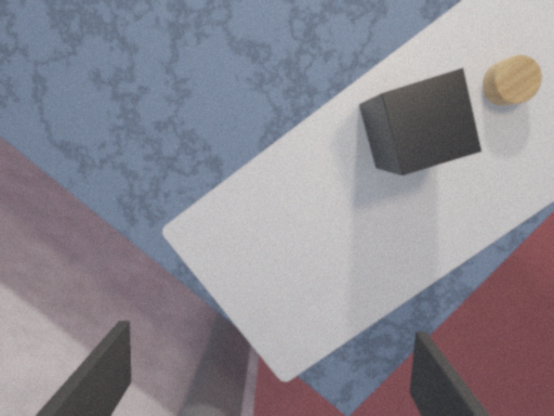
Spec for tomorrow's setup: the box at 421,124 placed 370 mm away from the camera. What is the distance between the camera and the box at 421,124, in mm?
337 mm.
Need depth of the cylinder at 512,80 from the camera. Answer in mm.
400 mm.
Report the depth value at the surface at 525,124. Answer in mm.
433 mm.
